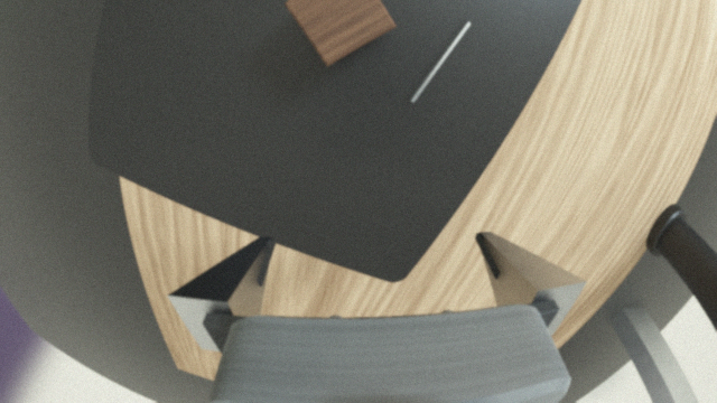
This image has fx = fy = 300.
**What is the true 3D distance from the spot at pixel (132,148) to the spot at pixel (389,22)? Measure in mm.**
259 millimetres

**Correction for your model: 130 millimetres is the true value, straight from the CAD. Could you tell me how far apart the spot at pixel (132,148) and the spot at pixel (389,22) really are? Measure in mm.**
130 millimetres

